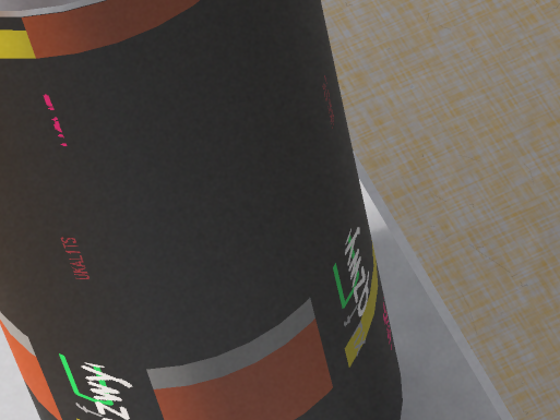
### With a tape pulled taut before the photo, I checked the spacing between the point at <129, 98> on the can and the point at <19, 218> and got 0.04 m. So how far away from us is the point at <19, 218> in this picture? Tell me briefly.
0.431 m from the camera.

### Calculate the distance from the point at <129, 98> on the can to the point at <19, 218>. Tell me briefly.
It's 0.04 m, as stated.

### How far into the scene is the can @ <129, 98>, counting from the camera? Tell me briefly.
It's 0.402 m away.

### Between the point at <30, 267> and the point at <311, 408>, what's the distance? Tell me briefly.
0.072 m

